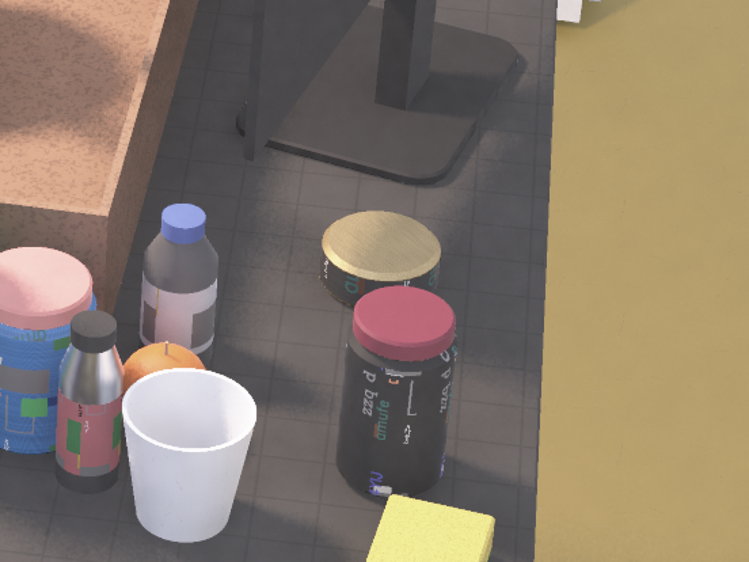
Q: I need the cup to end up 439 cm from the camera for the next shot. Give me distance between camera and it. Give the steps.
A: True span ≈ 11.4 cm
Opposite edges: (189, 368), (189, 542)
Span in pixels = 542 − 368 = 174 px
Focal length ≈ 3480 px
Depth = focal length × true span / span in pixels = 3480 × 11.4 / 174 = 228.0 cm
